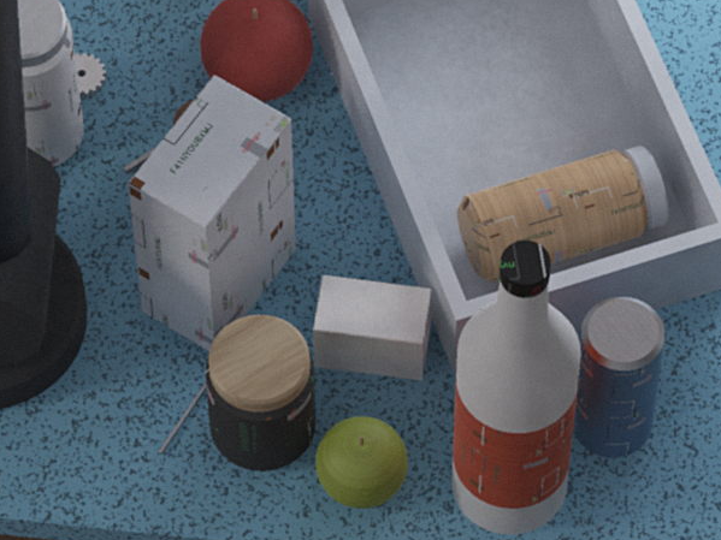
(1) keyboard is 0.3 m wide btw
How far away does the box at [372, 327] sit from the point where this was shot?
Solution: 2.54 m
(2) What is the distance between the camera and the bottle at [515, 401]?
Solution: 2.36 m
